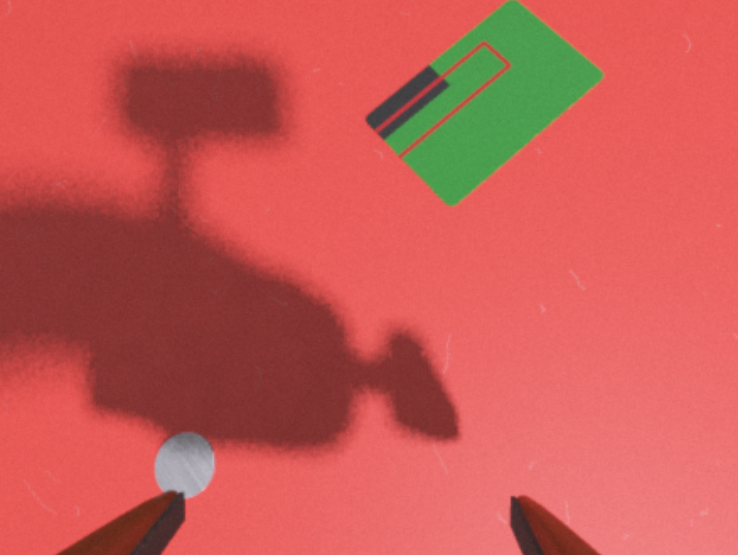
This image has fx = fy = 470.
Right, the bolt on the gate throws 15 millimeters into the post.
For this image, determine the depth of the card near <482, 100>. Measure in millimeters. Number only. 192
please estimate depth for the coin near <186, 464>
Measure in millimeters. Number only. 174
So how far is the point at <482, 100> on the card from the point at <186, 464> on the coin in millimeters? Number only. 180
